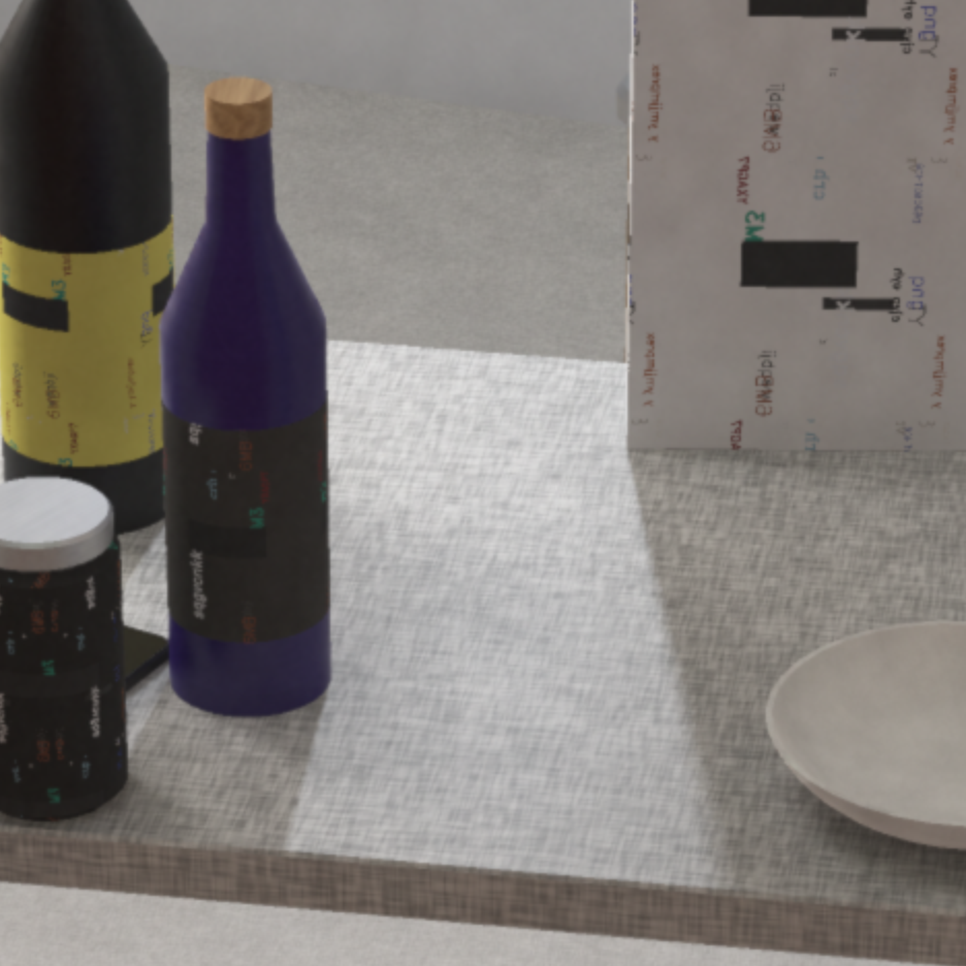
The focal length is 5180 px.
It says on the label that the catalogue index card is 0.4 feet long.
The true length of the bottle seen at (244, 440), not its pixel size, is 1 foot.
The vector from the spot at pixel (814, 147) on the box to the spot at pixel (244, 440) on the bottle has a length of 1.3 feet.
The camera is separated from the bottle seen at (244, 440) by 7.7 feet.
